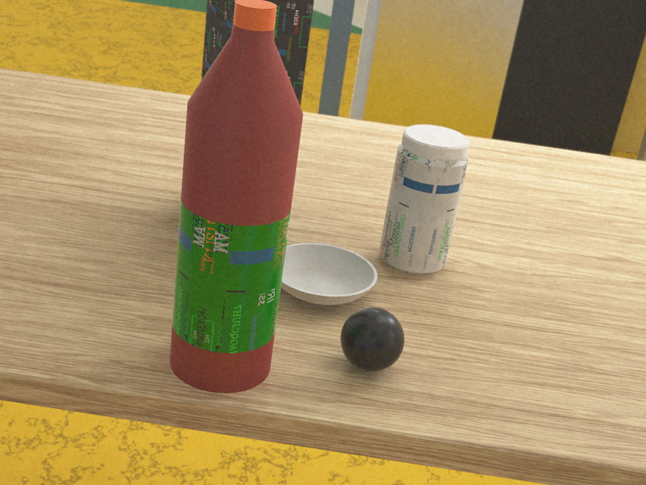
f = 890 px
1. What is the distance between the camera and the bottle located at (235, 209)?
I'd estimate 66.2 centimetres.
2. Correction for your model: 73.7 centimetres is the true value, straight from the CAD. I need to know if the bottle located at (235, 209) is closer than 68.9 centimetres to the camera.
No
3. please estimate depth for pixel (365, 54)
That's 365.1 centimetres.
